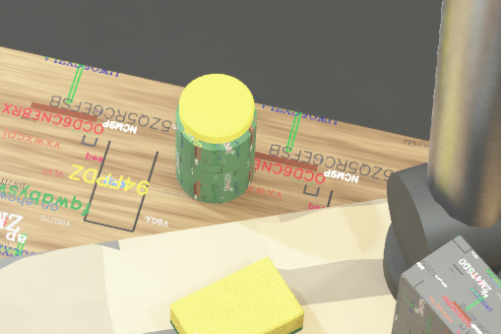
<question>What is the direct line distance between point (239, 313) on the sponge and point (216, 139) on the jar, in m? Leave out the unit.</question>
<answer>0.16</answer>
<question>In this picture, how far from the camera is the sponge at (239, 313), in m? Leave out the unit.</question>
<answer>2.32</answer>
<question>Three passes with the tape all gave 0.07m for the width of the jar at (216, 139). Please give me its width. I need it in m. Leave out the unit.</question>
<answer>0.07</answer>
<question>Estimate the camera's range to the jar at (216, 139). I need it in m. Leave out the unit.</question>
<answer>2.25</answer>
